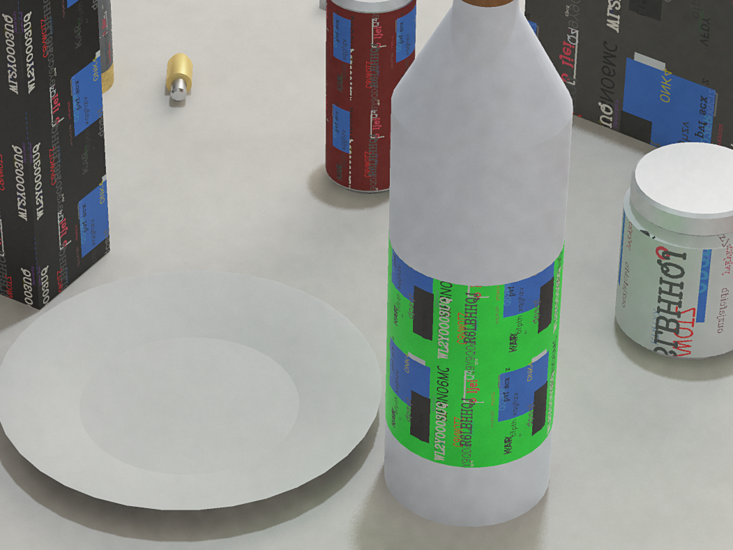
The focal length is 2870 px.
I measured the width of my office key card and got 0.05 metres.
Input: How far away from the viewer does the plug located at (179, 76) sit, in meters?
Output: 1.82 metres or so.
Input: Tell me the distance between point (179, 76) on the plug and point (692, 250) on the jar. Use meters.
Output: Roughly 0.41 metres.
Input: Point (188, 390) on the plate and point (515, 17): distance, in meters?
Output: About 0.33 metres, straight-line.
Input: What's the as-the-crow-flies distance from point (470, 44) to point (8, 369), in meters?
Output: About 0.36 metres.
